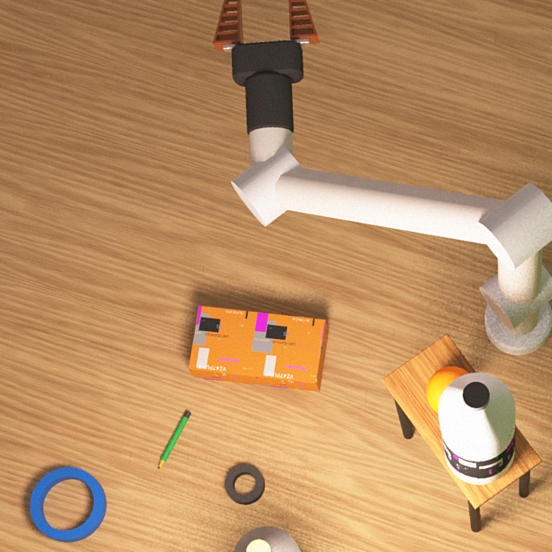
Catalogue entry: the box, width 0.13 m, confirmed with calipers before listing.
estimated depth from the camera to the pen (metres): 3.44
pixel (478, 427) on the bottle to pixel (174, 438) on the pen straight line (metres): 0.91
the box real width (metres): 0.13
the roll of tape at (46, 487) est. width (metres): 0.14
